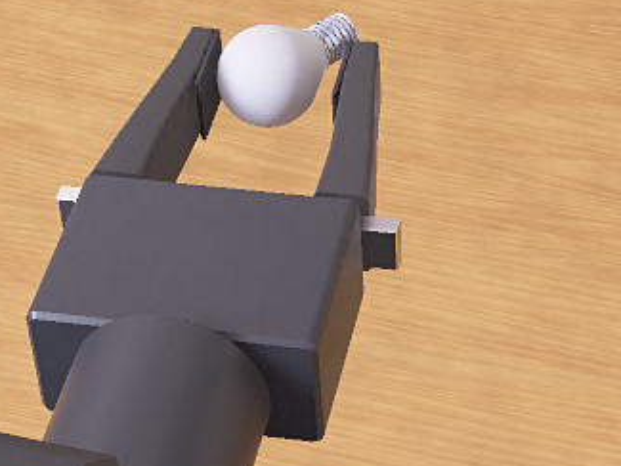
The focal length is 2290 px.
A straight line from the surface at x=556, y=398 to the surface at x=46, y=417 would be 15.4 inches long.
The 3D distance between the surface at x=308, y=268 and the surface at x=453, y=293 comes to 48 inches.
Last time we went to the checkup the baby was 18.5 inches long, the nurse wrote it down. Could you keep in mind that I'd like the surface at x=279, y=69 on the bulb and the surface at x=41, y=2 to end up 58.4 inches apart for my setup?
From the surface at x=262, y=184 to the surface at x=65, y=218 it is 48.6 inches.
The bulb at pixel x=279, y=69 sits 27.4 inches from the camera.
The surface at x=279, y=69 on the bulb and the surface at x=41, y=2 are 53.9 inches apart.
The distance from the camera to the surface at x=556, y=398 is 69.4 inches.
